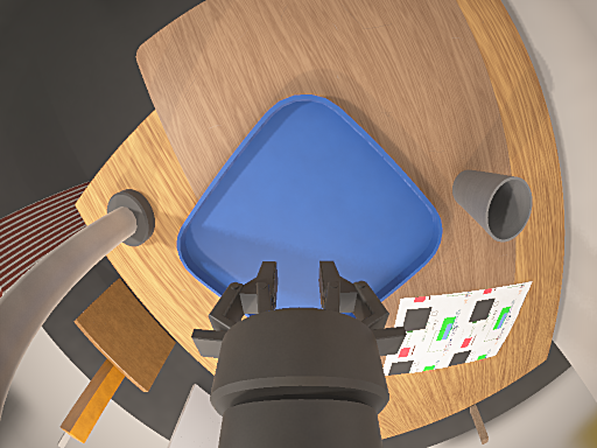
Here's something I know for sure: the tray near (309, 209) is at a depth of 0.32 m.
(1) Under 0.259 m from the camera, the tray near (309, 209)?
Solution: No.
